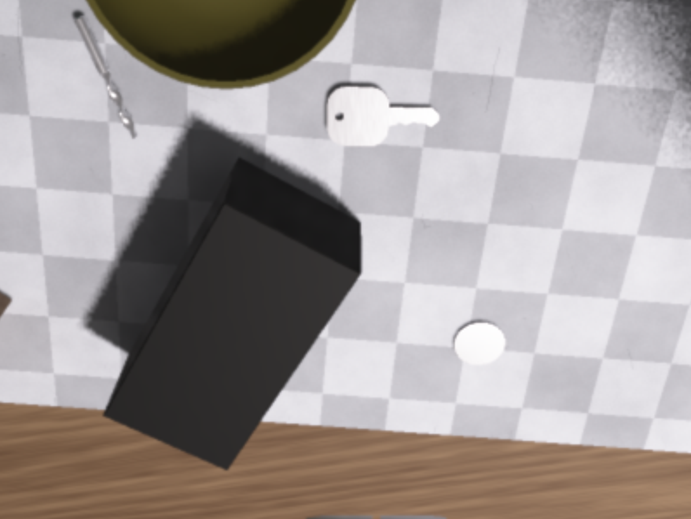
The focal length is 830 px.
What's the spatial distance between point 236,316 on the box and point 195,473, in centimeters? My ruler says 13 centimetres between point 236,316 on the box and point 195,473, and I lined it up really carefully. 13
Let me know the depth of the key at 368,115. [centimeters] 31.3
